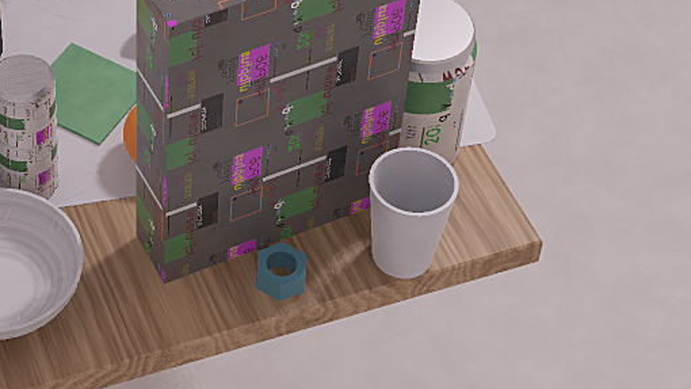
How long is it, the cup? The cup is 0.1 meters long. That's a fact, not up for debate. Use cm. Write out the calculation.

Physical span = 10.0 cm (given)
So the length is 10.0 cm.
